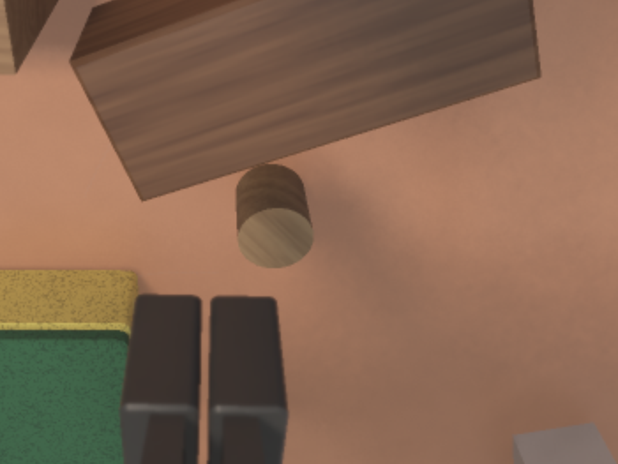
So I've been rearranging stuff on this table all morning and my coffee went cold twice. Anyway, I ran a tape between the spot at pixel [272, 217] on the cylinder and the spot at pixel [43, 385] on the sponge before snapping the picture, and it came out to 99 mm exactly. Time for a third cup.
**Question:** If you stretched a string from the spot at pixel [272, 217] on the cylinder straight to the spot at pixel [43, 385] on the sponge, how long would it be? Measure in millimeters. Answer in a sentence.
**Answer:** Measured in 3D, the distance from the spot at pixel [272, 217] on the cylinder to the spot at pixel [43, 385] on the sponge is 99 mm.

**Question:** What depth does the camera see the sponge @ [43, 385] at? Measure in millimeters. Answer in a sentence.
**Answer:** The camera sees the sponge @ [43, 385] at a depth of 228 mm.

